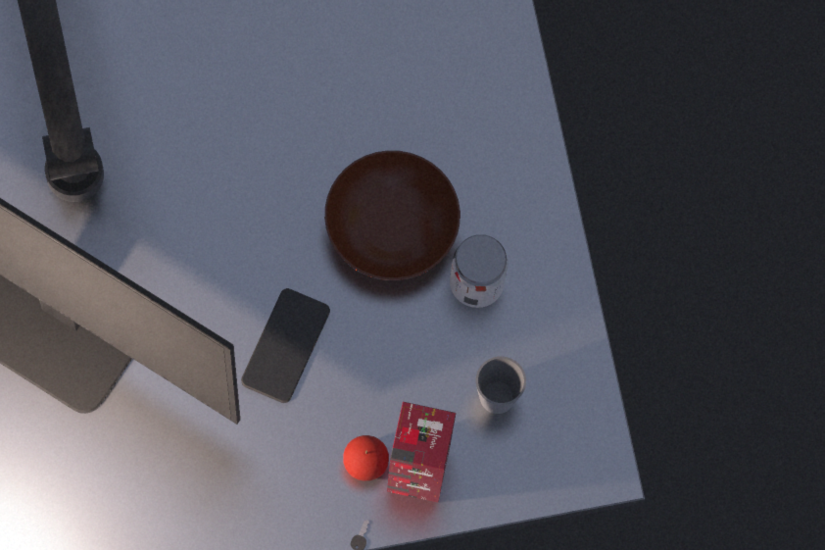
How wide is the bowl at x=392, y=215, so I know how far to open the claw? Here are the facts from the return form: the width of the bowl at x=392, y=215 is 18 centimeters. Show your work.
Physical size = 18.0 cm (from the question)
No estimate is needed, so the answer is 18.0 cm.
